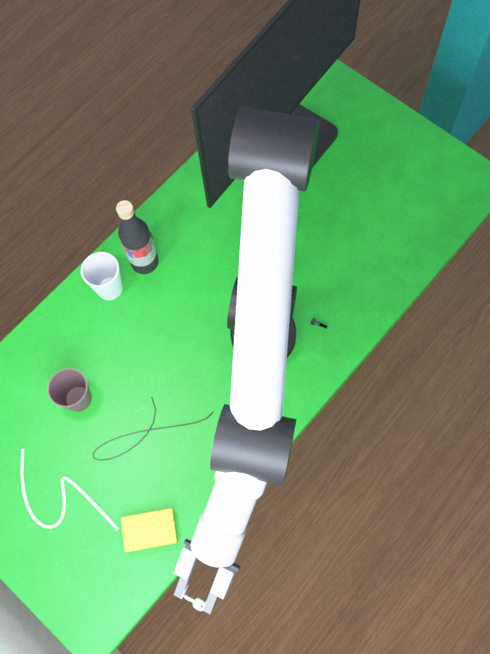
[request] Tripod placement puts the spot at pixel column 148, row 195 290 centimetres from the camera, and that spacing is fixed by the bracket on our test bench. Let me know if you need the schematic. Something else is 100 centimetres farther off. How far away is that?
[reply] 390 centimetres
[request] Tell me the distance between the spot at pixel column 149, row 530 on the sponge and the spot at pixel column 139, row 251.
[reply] 63.6 centimetres
